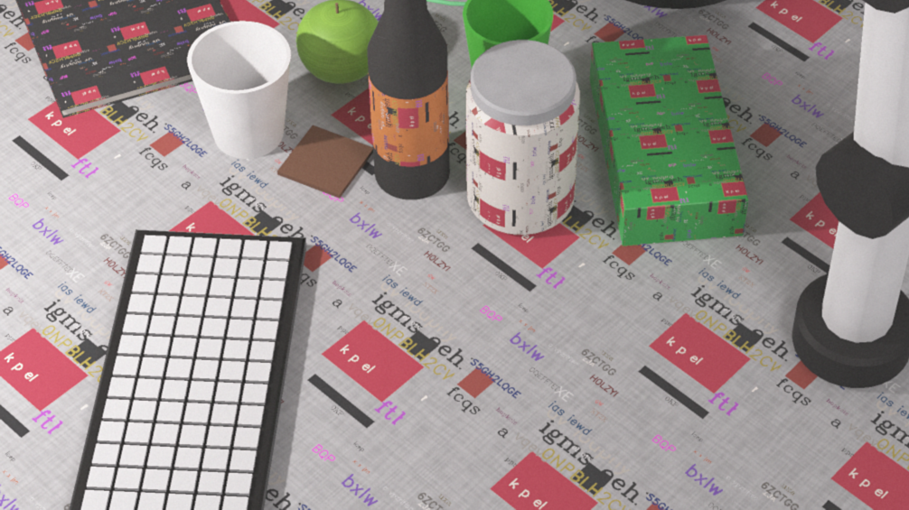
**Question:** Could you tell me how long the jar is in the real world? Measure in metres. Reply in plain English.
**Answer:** About 0.15 m.

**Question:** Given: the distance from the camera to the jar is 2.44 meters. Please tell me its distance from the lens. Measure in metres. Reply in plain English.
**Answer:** It's 2.44 m.

